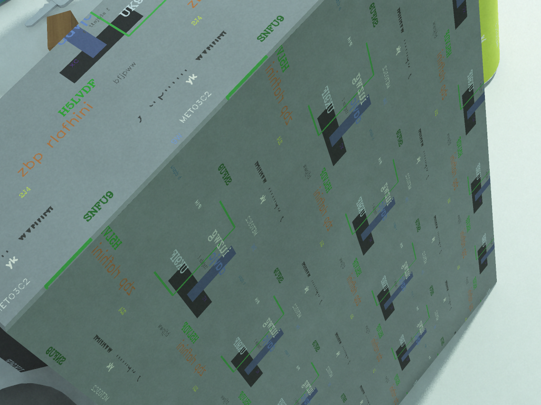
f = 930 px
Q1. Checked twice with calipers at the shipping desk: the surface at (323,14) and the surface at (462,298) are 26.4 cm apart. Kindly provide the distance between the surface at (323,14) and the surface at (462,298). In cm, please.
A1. 26.4 centimeters

